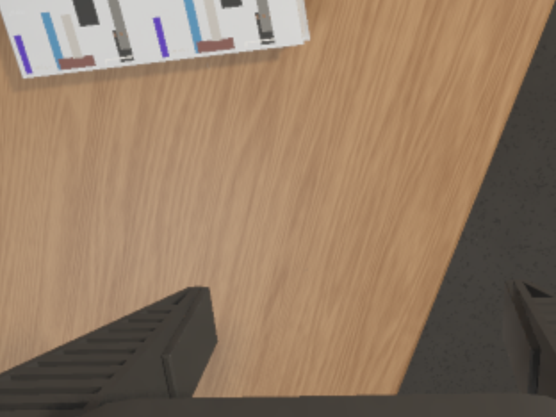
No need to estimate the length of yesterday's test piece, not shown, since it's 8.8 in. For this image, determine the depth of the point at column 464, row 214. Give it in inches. 10.6 in from the camera.
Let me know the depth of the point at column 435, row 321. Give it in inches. The depth is 41.9 in.
